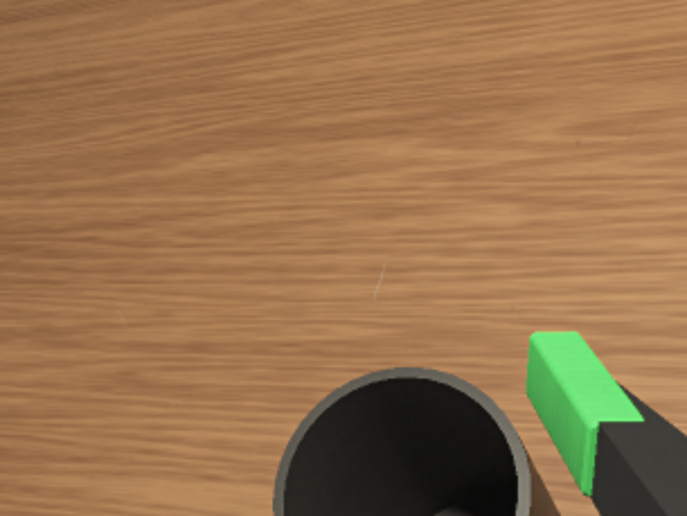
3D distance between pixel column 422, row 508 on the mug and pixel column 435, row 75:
21 centimeters
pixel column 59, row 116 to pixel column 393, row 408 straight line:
33 centimeters
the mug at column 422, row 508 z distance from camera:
34 centimeters
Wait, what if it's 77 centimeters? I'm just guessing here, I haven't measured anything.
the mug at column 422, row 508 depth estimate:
34 centimeters
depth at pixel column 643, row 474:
12 centimeters
